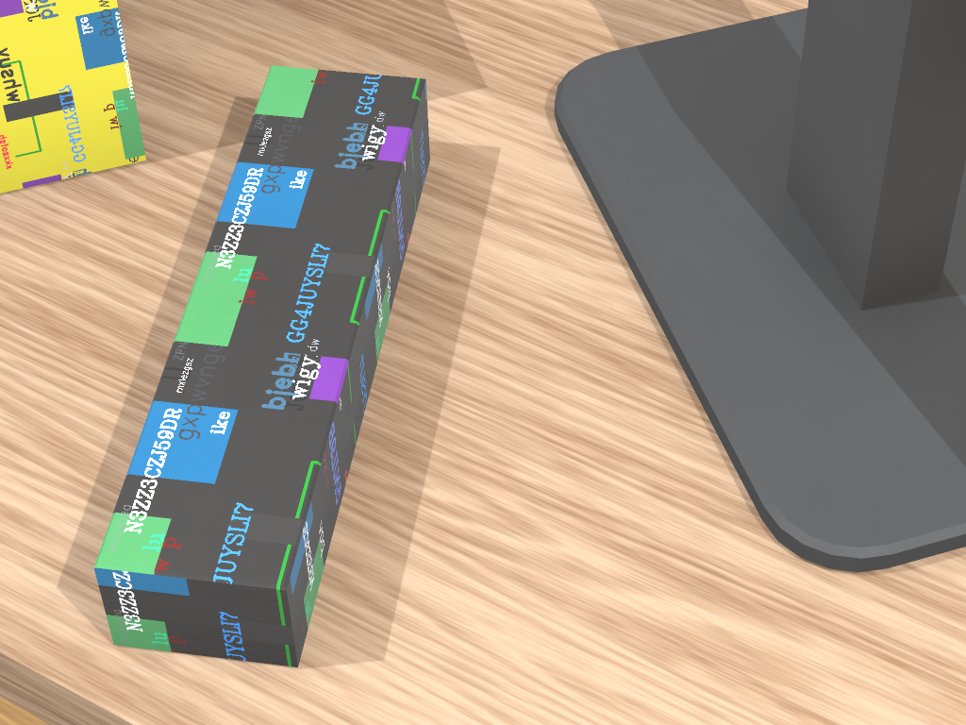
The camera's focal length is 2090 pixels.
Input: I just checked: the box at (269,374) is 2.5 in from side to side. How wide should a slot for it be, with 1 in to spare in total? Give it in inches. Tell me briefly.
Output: That would be 3.5 in.
